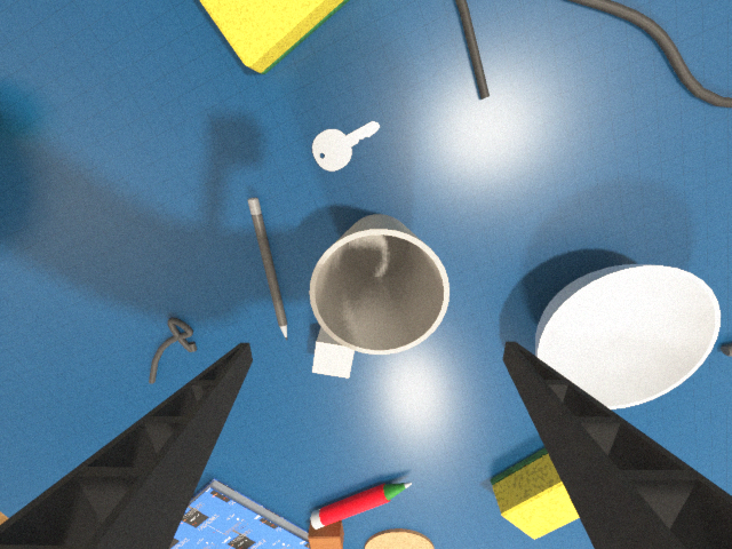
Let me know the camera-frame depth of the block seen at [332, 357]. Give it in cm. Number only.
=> 26.8
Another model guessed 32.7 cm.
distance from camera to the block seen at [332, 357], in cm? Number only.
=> 26.8
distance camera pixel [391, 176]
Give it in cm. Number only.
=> 24.1
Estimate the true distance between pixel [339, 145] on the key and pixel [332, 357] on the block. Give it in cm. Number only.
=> 16.6
